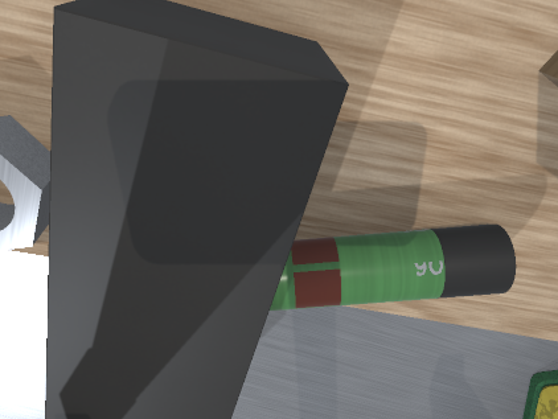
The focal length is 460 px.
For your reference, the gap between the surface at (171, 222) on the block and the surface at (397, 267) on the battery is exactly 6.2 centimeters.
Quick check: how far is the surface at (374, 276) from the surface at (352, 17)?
Around 6.1 centimeters
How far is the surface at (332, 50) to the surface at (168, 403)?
Around 9 centimeters
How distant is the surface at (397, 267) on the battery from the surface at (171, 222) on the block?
6.2 centimeters
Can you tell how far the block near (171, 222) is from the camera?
Around 8.2 centimeters
